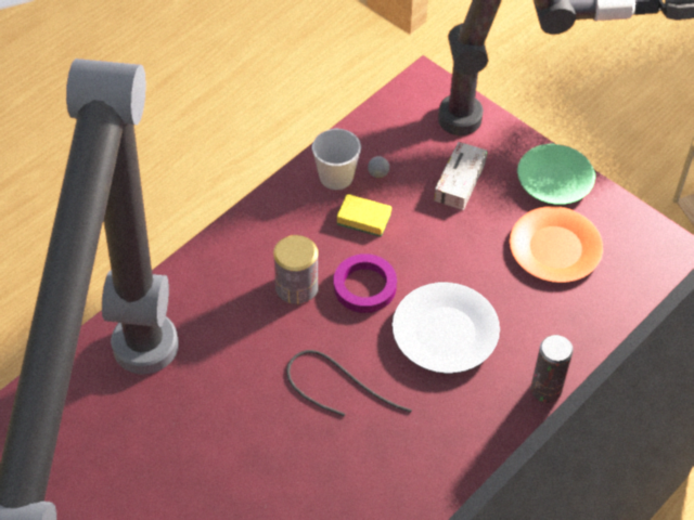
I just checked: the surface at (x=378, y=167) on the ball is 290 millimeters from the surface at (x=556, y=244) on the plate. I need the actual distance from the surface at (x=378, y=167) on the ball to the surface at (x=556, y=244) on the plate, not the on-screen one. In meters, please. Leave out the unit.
0.29

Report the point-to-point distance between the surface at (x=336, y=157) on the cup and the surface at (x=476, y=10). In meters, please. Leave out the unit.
0.32

